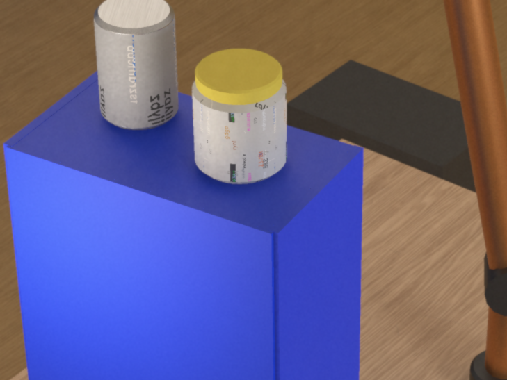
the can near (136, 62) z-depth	6.1 ft
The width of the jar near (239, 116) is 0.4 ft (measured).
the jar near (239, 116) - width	0.4 ft
